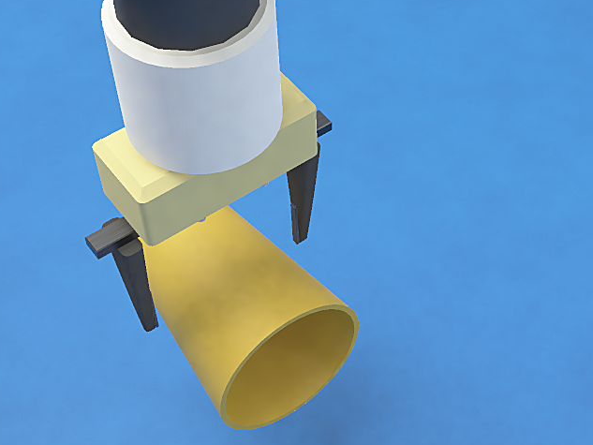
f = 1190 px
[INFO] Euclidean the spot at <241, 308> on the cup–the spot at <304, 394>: 8 cm.
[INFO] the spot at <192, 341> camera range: 58 cm.
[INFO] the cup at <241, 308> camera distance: 57 cm.
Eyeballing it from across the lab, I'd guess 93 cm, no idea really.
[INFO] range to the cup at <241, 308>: 57 cm.
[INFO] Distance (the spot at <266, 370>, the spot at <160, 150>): 19 cm.
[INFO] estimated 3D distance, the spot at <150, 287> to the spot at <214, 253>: 4 cm.
